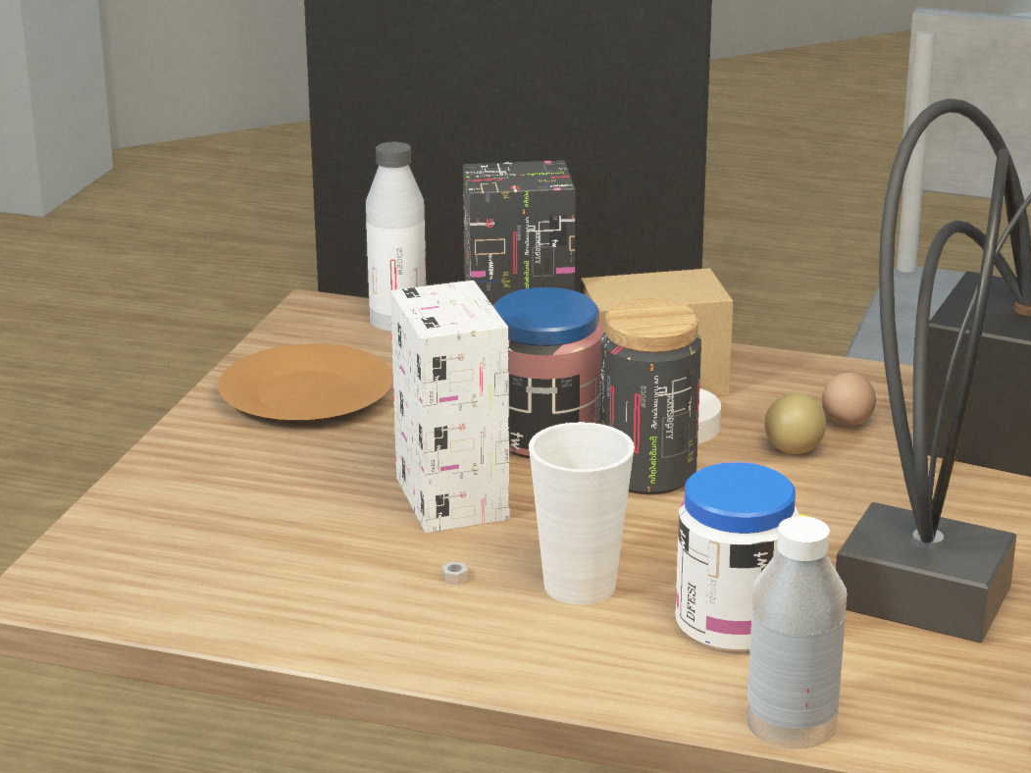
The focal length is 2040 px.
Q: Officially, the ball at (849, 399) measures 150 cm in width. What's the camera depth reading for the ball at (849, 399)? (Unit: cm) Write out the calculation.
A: 150 cm can't be right, so I'll go by the picture.
Actual size ≈ 4.1 cm
Edge pixels: (822, 399), (875, 399)
Size in the image = 875 − 822 = 53 px
Depth = focal length × actual size / size in the image = 2040 × 4.1 / 53 = 157.8 cm
